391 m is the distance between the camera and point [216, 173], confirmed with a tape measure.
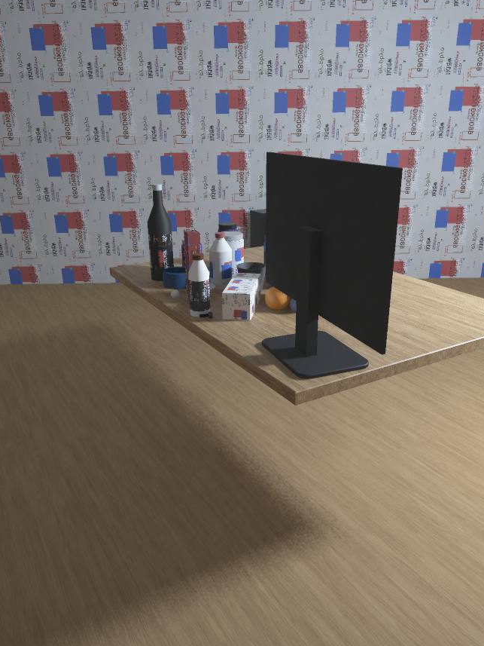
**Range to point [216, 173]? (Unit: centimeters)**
That 391 m doesn't fit this picture. I'd estimate 391 cm.

